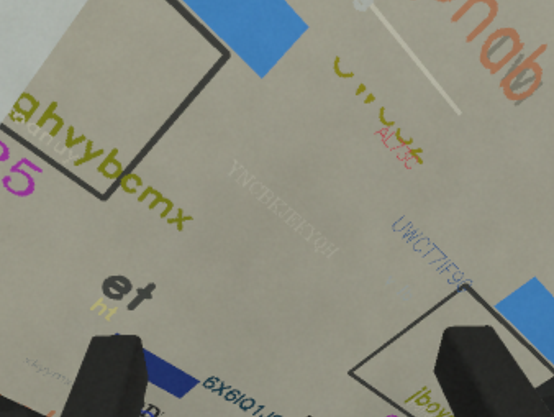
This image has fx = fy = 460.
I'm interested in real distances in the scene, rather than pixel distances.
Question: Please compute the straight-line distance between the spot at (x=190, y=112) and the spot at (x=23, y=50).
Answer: 4.3cm.

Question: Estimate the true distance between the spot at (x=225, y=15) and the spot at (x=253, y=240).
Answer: 6.4cm.

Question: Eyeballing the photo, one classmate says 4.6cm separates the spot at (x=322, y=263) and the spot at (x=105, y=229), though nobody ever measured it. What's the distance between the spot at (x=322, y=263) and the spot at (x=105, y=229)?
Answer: 6.8cm.

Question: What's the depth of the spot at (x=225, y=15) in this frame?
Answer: 11.4cm.

